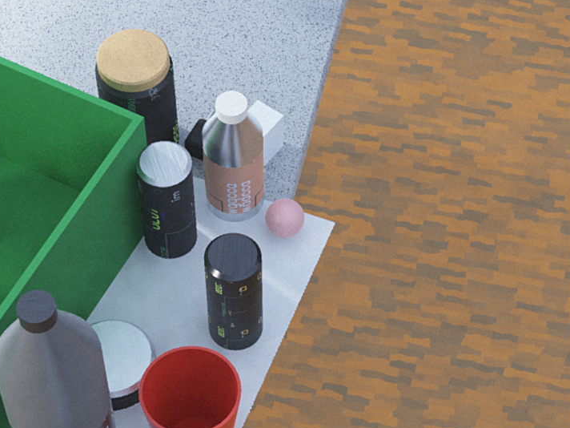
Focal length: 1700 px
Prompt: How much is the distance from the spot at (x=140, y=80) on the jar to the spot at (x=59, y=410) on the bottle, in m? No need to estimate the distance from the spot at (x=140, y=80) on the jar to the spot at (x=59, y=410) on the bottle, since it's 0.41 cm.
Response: About 0.41 m, going by the photo. Is 0.41 cm a typo?

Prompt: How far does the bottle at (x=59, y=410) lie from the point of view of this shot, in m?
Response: Roughly 1.37 m.

